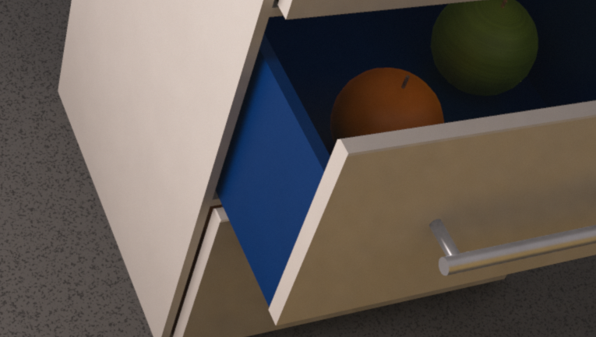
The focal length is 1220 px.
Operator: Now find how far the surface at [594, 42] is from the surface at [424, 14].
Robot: roughly 15.2 cm
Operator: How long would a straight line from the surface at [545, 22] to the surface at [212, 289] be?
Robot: roughly 32.3 cm
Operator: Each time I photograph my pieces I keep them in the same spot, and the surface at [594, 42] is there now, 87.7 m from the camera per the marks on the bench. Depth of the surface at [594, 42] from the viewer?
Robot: Roughly 87.7 cm. The 87.7 m figure must have the wrong number or unit.
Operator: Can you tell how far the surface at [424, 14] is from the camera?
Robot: roughly 97.3 cm
